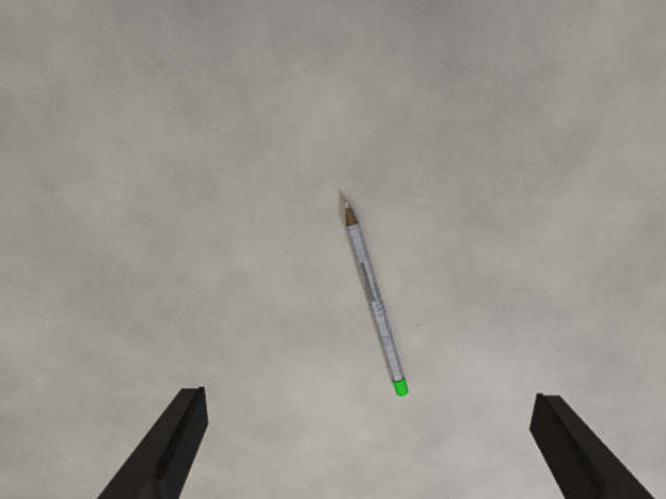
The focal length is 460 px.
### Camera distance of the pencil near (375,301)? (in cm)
about 24.6 cm

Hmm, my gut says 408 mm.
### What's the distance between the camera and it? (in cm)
about 24.6 cm

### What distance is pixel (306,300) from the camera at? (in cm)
about 25.4 cm

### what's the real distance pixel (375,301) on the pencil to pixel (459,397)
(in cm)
about 8.8 cm

